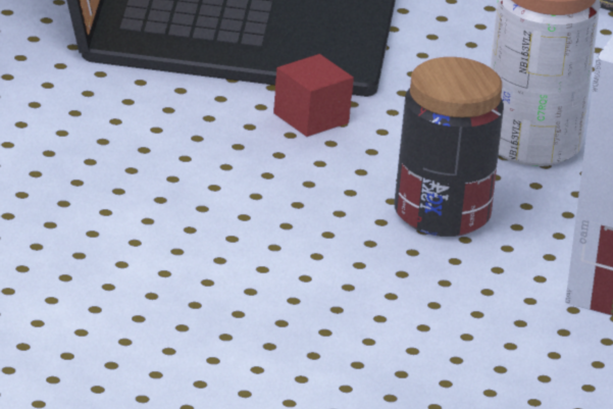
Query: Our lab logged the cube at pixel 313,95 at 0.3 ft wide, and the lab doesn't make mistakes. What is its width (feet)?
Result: 0.3 ft
